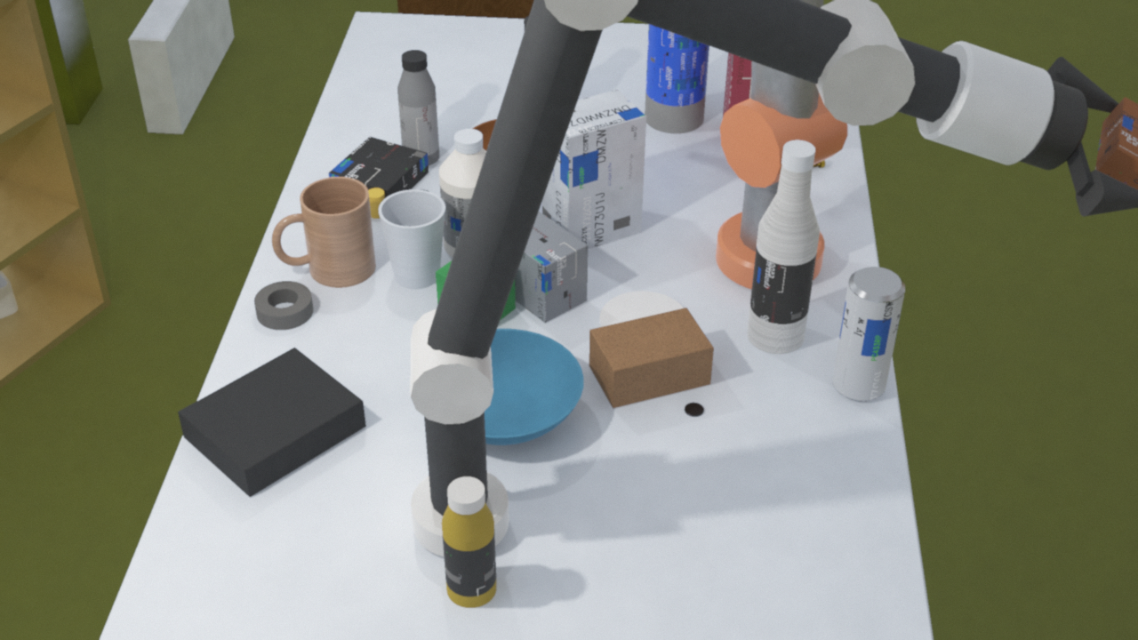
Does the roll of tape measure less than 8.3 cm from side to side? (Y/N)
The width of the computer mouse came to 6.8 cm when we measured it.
Y

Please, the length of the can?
13.8 cm

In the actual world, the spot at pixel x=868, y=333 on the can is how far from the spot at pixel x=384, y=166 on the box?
62.9 cm

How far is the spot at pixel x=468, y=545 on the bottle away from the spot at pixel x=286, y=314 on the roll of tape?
43.1 cm

